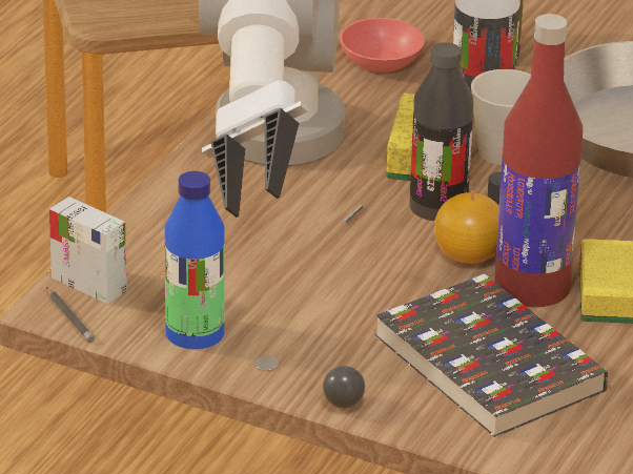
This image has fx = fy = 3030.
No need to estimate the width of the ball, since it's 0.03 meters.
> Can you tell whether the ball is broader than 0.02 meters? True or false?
true
